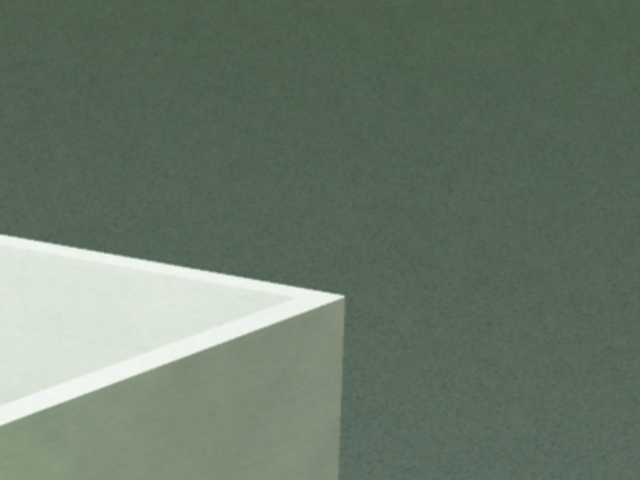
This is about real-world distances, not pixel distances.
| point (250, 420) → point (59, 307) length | 0.12 m |
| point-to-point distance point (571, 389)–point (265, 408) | 0.79 m |
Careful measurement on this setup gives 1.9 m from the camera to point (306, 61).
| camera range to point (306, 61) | 1.9 m |
